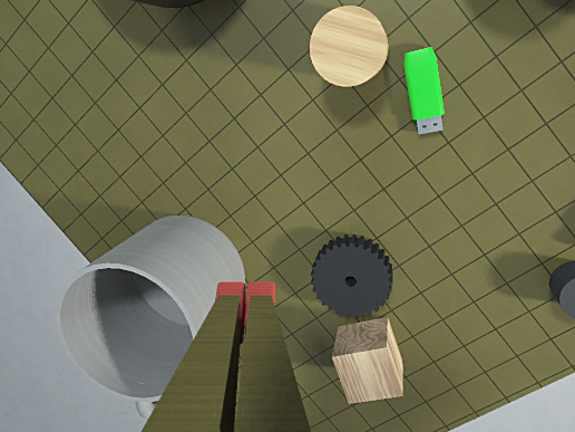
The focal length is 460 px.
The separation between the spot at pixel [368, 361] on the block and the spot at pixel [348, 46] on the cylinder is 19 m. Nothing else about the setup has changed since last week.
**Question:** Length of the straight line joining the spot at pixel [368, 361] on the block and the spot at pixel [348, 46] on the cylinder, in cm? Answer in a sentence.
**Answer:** About 19 cm, going by the photo. Is 19 m a typo?

